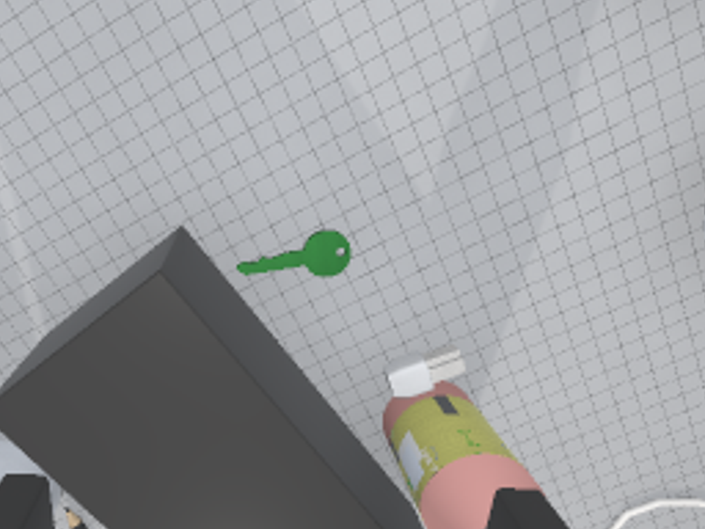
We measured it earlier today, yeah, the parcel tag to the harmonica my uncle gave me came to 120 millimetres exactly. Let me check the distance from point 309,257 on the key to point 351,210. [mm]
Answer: 25 millimetres
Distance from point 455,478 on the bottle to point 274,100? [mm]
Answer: 153 millimetres
